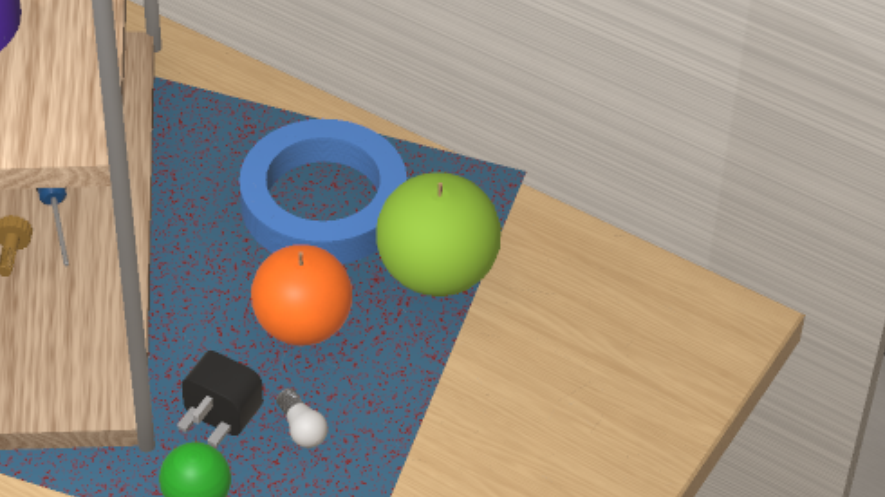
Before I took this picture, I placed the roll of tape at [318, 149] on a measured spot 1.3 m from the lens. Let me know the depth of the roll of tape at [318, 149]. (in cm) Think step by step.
Distance ≈ 130.0 cm, as given
Answer: 130.0 cm
